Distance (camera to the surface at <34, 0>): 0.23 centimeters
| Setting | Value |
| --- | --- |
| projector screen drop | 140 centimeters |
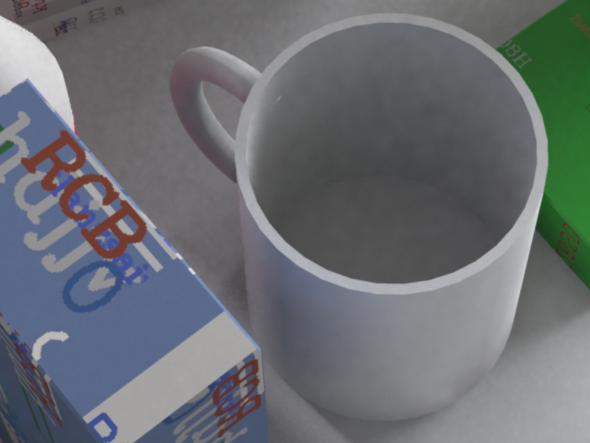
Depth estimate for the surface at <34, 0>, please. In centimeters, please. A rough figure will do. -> That 0.23 centimeters doesn't fit this picture. I'd estimate 67 centimeters.
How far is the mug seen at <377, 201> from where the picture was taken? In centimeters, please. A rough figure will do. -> 66 centimeters.
